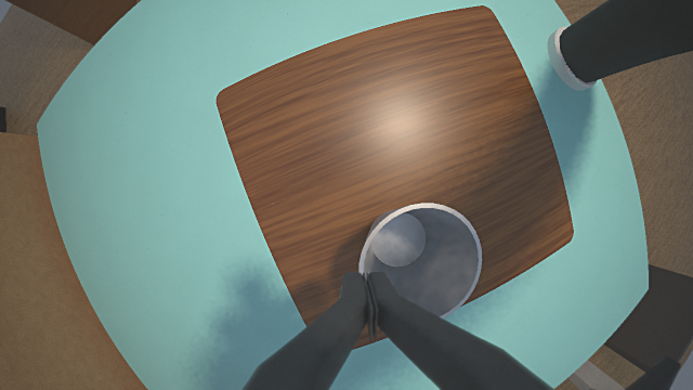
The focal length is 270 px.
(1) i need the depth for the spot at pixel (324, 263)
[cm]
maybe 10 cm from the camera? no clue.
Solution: Somewhere near 27.1 cm.
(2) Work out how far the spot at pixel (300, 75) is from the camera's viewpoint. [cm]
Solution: I'd estimate 26.2 cm.
